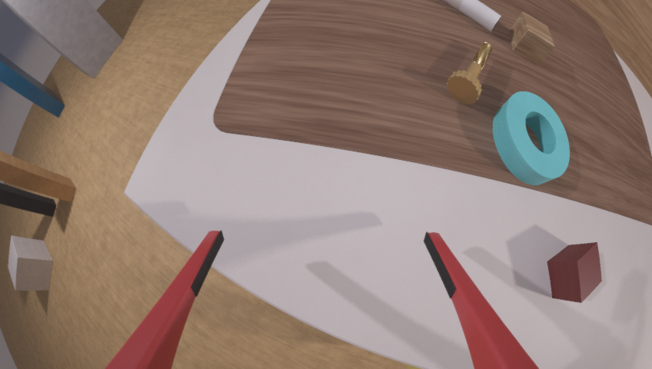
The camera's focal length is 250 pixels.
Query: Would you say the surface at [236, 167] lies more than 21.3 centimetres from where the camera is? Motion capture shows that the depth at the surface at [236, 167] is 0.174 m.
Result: No
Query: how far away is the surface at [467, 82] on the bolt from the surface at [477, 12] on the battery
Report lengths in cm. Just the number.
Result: 12.8
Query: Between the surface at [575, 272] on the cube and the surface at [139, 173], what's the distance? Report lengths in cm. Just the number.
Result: 37.2
